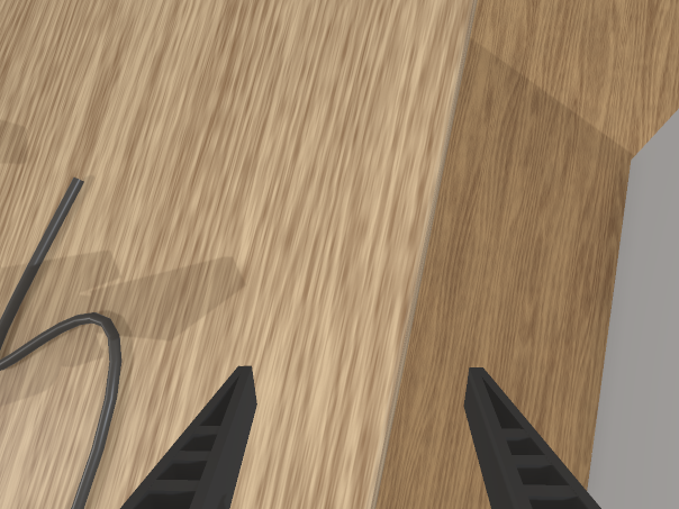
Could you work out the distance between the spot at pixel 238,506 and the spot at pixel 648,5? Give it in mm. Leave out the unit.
1196
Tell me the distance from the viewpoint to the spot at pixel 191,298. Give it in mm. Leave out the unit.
271
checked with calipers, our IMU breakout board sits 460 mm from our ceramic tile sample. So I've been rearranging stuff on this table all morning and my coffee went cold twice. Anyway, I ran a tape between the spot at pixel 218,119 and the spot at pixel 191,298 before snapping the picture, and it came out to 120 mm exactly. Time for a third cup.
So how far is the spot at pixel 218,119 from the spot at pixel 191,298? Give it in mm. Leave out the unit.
120
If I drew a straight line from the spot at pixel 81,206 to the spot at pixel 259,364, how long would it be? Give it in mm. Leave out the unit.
175
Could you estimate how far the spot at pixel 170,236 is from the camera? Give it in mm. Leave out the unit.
287
